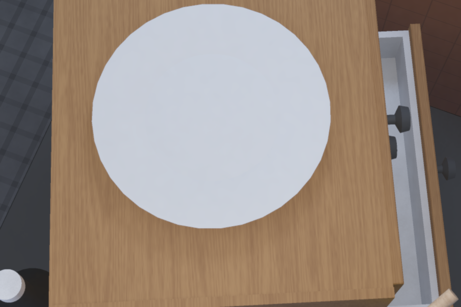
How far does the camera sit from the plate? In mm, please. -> Maybe 943mm.
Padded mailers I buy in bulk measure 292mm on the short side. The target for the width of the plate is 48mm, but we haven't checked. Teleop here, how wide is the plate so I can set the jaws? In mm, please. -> Somewhere near 221mm.
